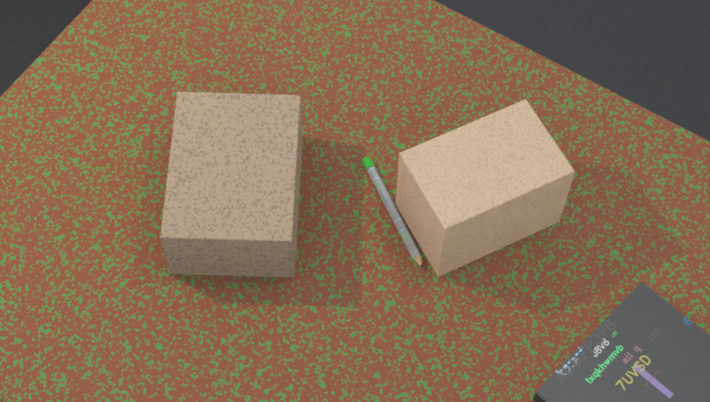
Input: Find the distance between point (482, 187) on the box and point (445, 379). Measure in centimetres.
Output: 17.7 cm
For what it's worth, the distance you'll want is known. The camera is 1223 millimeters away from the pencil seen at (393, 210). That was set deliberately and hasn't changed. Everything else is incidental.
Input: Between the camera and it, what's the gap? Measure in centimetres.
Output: 122.3 cm
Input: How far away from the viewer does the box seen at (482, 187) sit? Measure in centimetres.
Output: 113.5 cm
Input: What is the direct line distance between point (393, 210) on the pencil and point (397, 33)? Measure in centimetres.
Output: 21.7 cm
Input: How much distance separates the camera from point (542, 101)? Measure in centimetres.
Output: 129.5 cm
